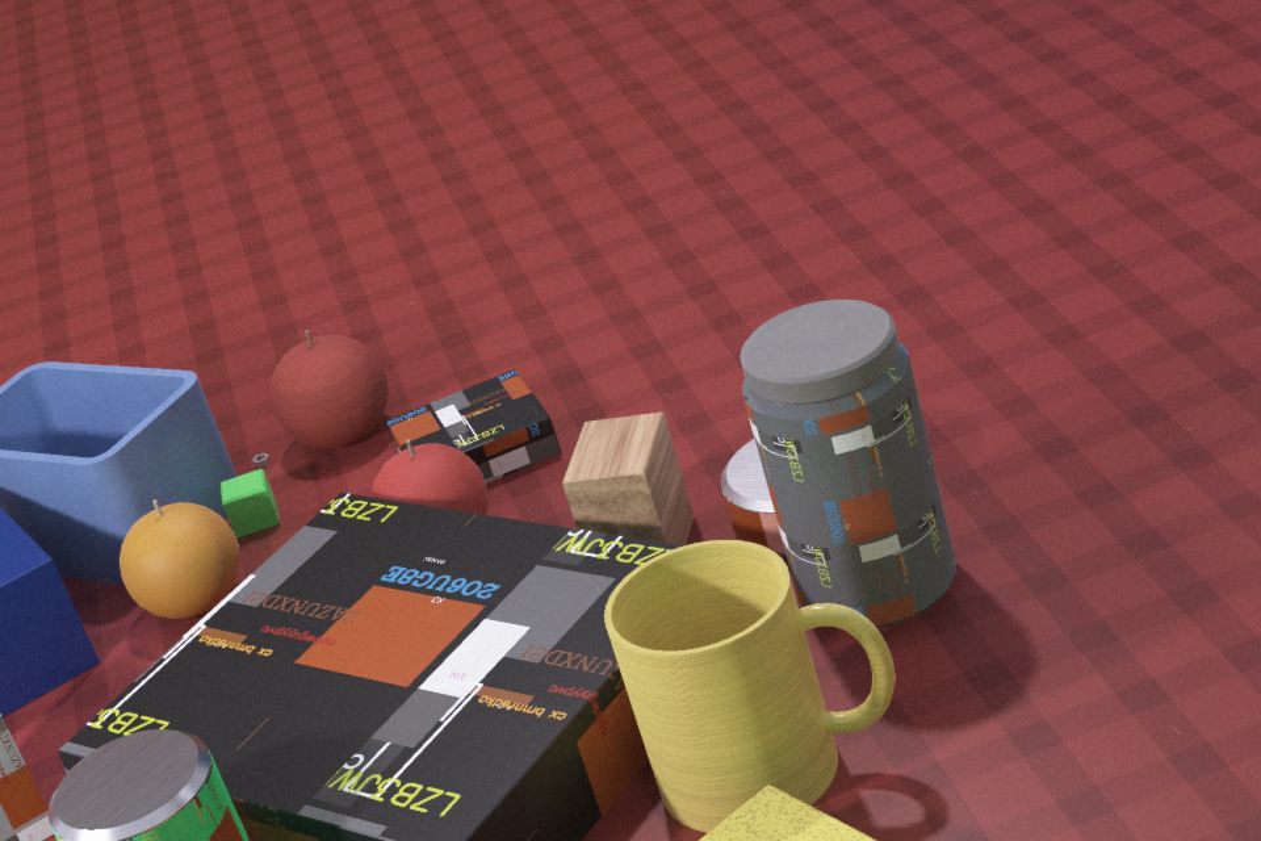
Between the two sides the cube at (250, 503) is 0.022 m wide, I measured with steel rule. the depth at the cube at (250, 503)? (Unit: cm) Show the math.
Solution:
Physical span = 2.2 cm, as given
Edges: (226, 511), (273, 495)
Span in the image = sqrt((273 - 226)^2 + (511 - 495)^2) = 50 px
Focal length: about 2320 px
Depth = focal length * physical span / span in the image = 2320 * 2.2 / 50 = 102.1 cm
